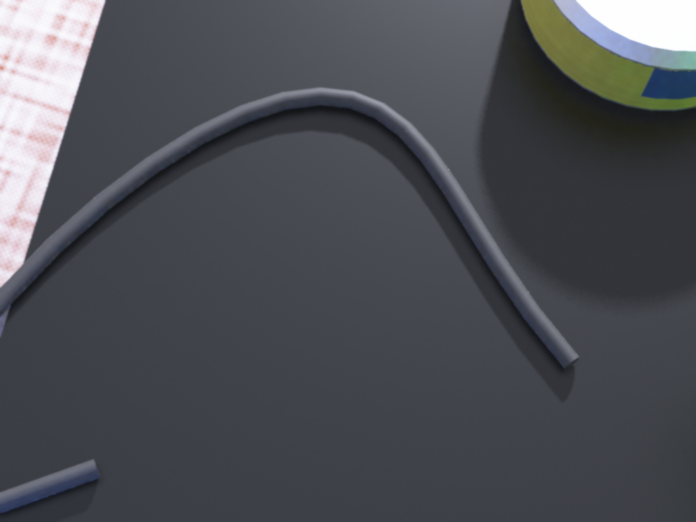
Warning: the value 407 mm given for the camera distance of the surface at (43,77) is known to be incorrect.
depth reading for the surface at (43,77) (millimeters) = 488
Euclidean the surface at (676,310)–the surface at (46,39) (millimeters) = 211
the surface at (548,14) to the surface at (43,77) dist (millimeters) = 157
